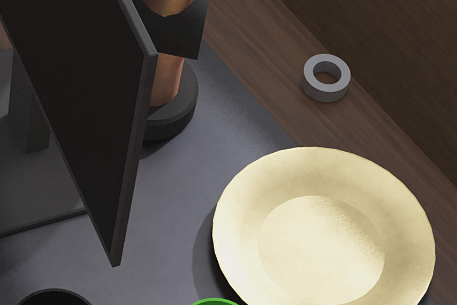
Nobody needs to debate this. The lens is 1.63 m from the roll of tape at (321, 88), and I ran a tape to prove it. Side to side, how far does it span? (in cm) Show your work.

Distance from the camera = 163.0 cm (from the question)
Opposite edges: (302, 71), (348, 84)
Size in the image = √((348 − 302)² + (84 − 71)²) = 48 px
Focal length ≈ 2020 px
Actual size = distance from the camera × size in the image ÷ focal length = 163.0 × 48 ÷ 2020 = 3.9 cm
